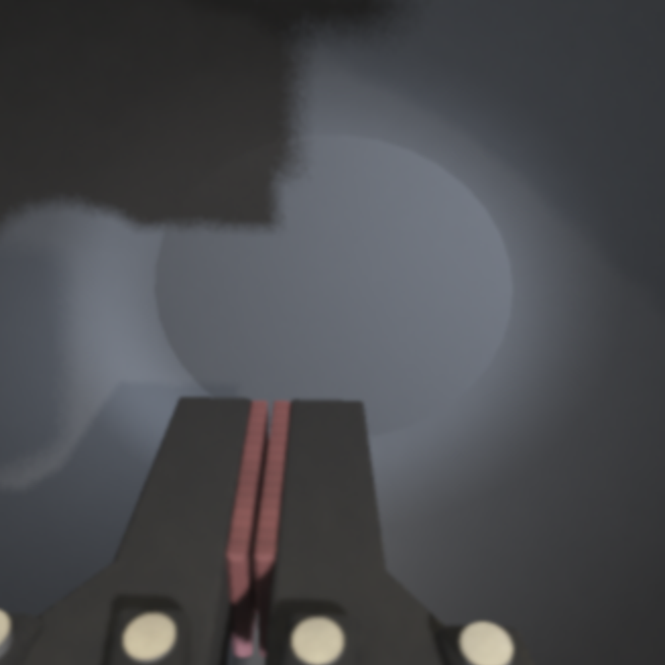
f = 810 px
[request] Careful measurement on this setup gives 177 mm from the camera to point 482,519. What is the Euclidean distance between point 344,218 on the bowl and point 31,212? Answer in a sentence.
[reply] It comes to 56 mm.
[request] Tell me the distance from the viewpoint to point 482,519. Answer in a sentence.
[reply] No need to estimate: it's 177 mm.
